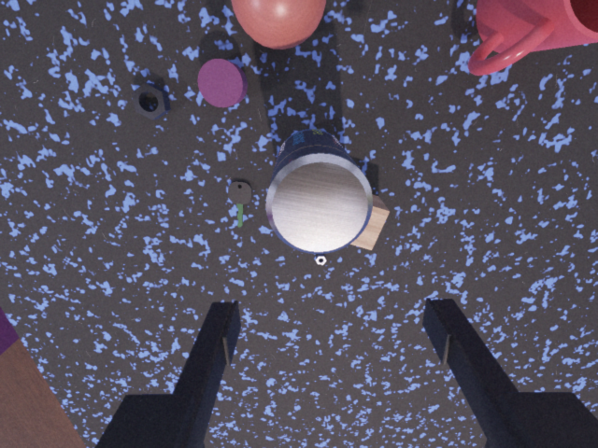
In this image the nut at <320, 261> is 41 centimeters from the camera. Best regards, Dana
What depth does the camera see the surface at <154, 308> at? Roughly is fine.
44 centimeters.
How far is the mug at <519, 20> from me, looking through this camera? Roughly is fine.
25 centimeters.
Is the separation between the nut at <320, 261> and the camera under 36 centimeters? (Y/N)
N.
